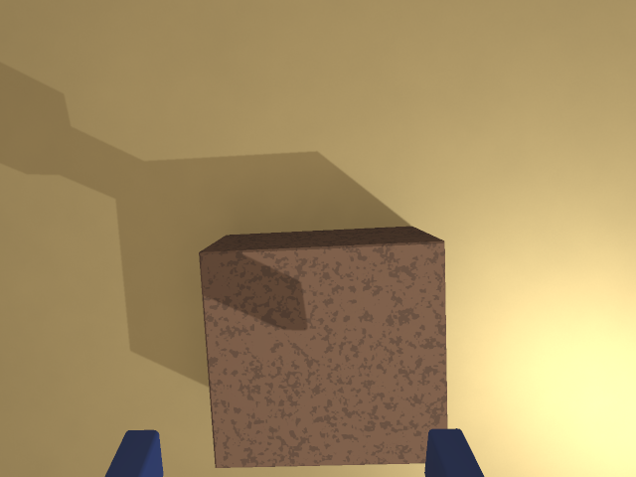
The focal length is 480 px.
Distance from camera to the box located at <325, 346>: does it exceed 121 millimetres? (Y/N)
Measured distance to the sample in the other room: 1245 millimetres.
Y
